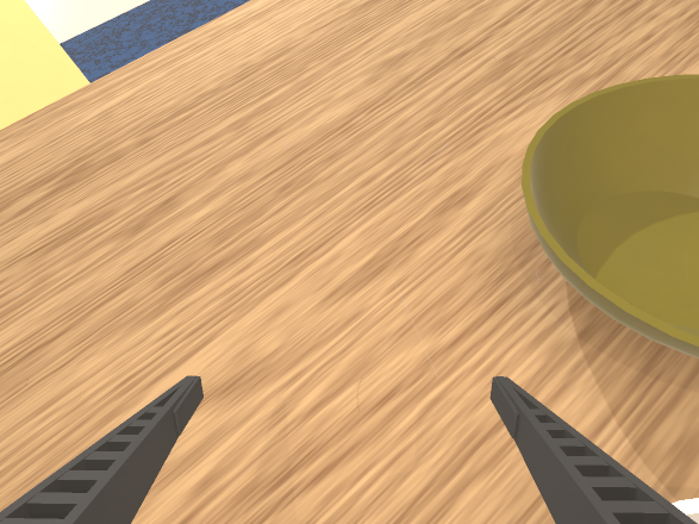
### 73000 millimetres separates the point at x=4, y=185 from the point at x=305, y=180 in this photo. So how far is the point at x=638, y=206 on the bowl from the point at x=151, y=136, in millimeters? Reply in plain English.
It's about 332 millimetres.

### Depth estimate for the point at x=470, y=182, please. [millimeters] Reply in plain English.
202 millimetres, roughly.

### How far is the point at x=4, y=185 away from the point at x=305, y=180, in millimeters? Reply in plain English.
Roughly 265 millimetres. The 73000 millimetres figure must have the wrong number or unit.

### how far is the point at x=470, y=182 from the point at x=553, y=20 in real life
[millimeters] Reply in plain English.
186 millimetres

